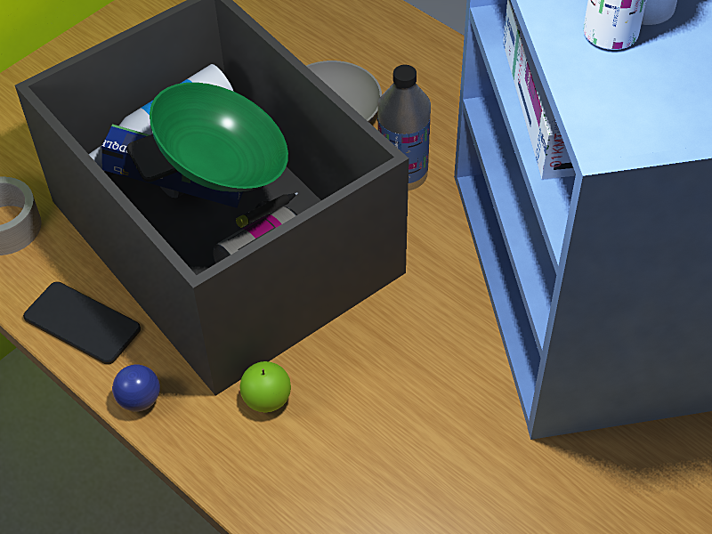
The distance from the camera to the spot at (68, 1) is 75 in.
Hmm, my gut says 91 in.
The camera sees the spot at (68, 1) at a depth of 75 in.
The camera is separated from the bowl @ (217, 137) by 59 in.
